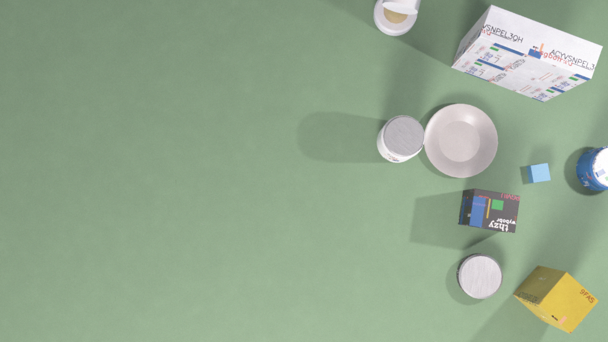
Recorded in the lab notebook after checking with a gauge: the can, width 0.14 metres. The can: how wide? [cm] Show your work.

Actual size = 14.0 cm (as stated)
So the width is 14.0 cm.
